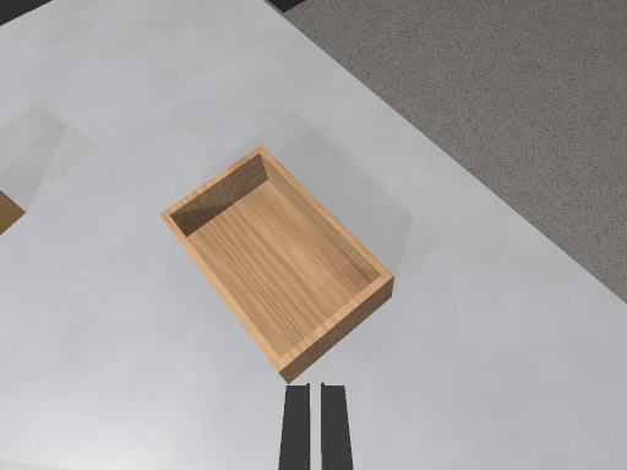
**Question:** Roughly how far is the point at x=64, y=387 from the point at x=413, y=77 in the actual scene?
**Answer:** Approx. 57.2 inches

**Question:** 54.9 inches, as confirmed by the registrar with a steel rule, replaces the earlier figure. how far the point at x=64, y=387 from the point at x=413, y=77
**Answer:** 54.9 inches

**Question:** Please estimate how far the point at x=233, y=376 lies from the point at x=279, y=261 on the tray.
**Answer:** Approx. 2.5 inches

